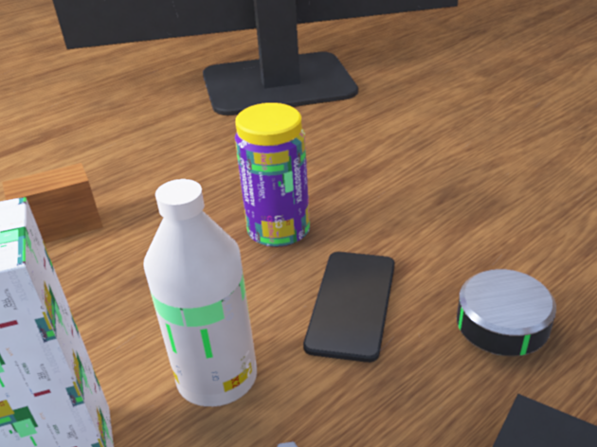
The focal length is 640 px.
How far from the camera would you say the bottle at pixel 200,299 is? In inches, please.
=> 17.9
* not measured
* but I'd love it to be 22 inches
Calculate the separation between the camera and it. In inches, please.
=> 17.9
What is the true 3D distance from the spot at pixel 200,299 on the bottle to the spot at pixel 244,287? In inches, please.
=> 1.8
